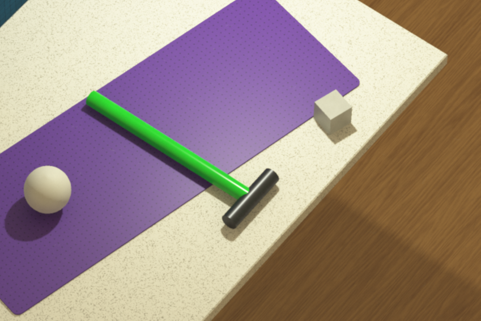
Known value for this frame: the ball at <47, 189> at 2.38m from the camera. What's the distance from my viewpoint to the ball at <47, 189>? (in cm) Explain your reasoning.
Depth: about 238.0 cm (given)
Answer: 238.0 cm
